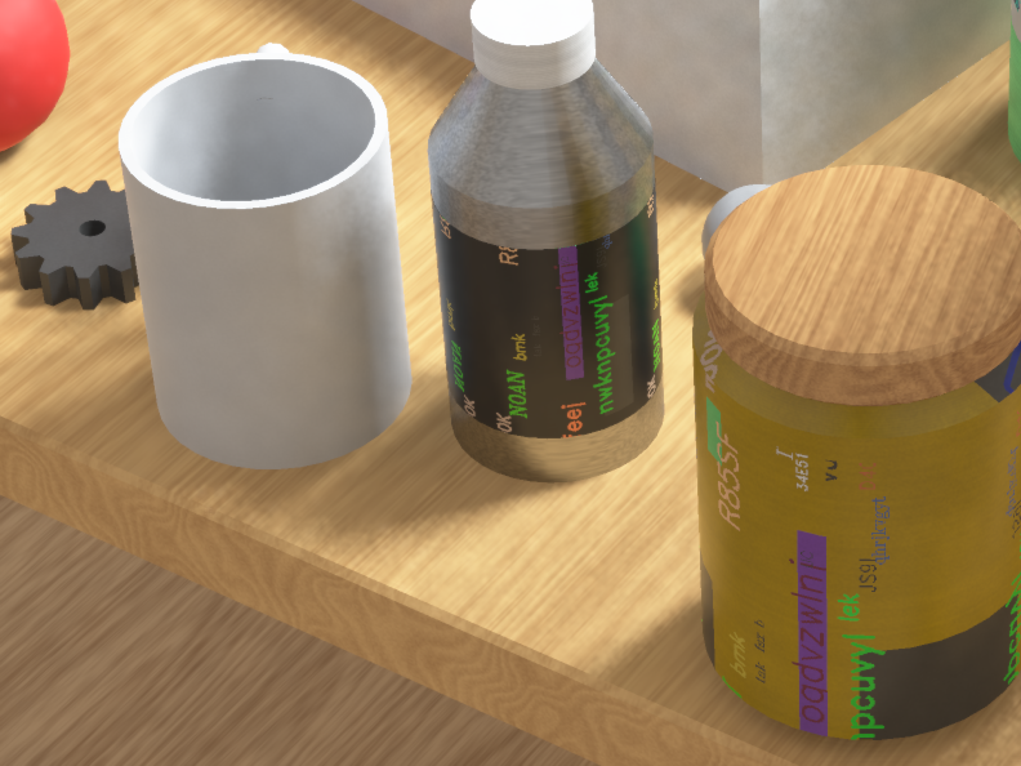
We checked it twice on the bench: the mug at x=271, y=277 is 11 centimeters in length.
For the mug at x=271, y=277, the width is 7 centimeters.
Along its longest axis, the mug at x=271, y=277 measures 11 centimeters.
